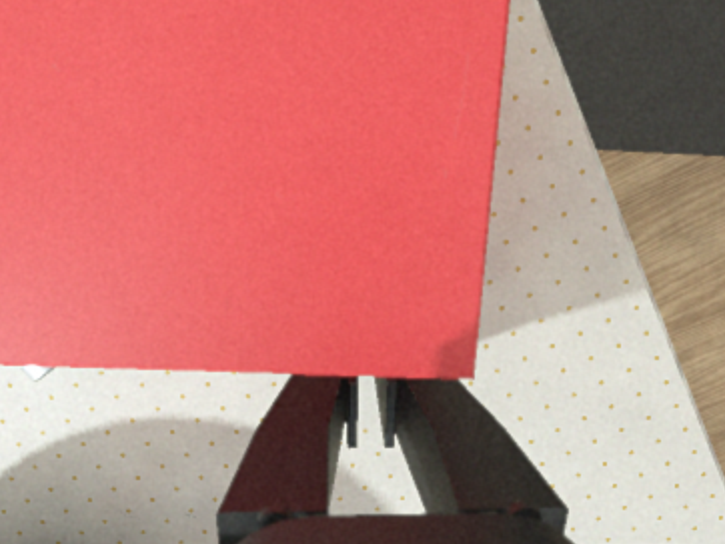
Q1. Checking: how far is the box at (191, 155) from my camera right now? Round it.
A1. 8 cm from the camera.

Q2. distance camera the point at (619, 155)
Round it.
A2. That's 108 cm.

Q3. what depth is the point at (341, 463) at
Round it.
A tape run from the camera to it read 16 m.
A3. That 16 m doesn't fit this picture. I'd estimate 16 cm.

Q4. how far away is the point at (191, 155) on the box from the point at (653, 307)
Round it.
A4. My estimate is 14 cm.

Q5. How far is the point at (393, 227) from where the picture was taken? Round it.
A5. It's roughly 8 cm from the lens.

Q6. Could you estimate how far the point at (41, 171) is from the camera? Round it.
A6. I'd estimate 8 cm.

